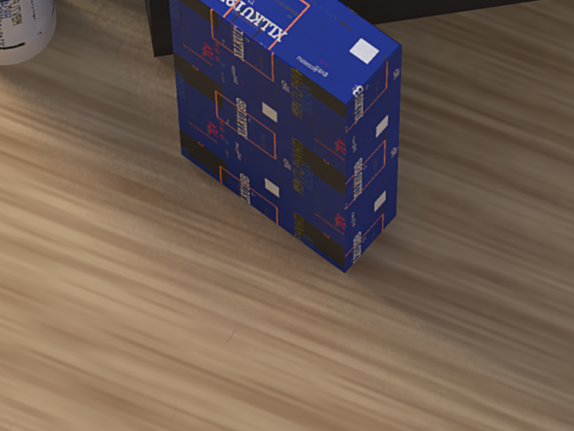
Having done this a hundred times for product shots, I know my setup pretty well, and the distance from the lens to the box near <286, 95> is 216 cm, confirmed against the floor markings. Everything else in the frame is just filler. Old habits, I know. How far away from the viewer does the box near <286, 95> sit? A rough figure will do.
According to the information above, 216 cm.
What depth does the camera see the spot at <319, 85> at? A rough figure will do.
212 cm from the camera.
